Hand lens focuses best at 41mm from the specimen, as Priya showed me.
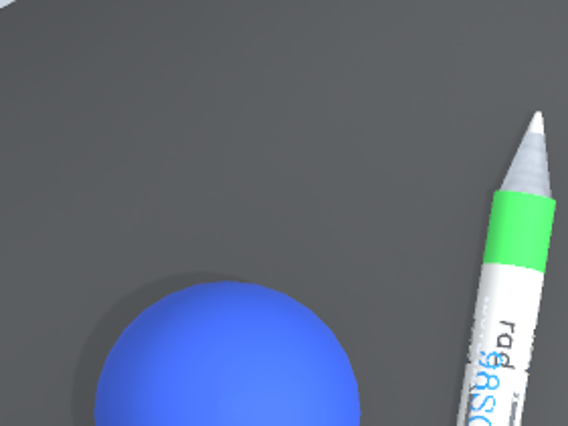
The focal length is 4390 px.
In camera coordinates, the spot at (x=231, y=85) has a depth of 647mm.
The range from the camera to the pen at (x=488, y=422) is 632mm.
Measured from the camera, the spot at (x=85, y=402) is 642mm away.
